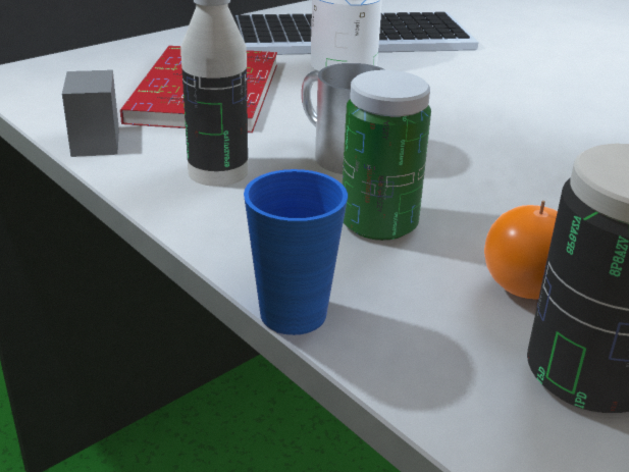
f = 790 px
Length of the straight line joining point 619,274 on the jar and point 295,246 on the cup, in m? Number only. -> 0.19
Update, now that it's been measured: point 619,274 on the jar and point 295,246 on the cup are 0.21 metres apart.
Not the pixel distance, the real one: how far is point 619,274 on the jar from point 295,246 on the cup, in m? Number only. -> 0.21
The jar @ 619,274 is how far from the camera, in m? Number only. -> 0.47
